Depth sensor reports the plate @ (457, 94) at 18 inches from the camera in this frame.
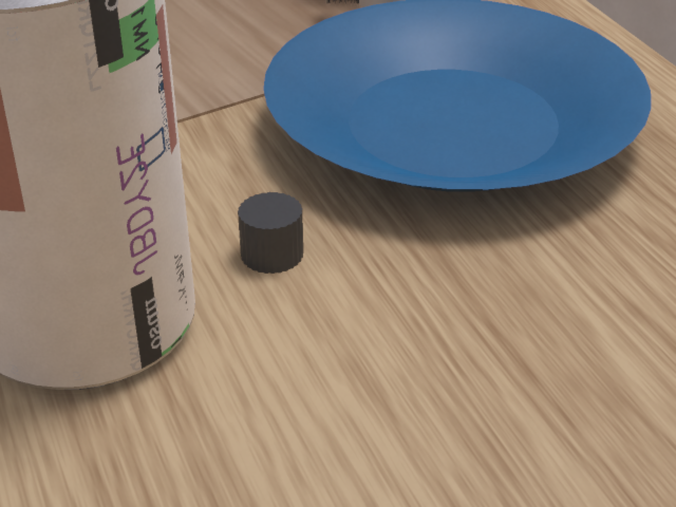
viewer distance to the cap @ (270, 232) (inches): 14.4
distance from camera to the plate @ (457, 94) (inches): 18
